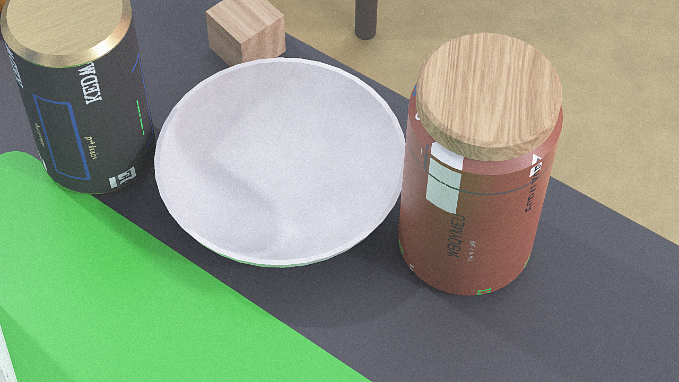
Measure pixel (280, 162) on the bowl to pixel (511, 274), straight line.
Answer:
About 149 mm
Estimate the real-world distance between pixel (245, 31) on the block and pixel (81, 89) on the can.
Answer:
About 138 mm
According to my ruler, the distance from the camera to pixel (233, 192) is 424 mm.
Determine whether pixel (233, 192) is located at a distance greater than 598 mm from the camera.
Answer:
No
